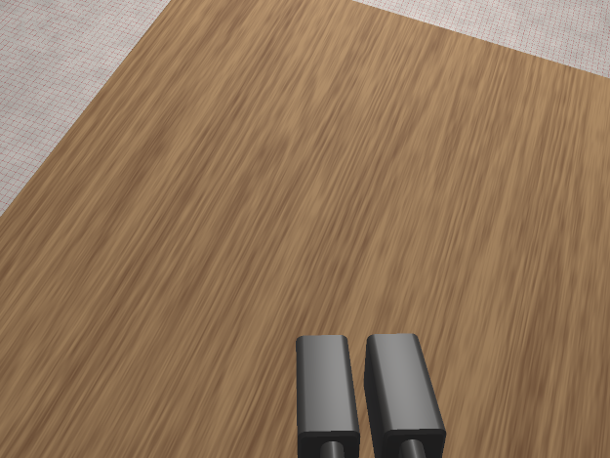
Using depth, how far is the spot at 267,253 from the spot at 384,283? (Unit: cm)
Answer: It comes to 7.2 cm.
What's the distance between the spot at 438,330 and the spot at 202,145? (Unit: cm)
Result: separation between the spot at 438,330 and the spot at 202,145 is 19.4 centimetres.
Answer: Straight line: 19.4 cm.
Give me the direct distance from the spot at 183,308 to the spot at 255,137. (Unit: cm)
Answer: Straight line: 13 cm.
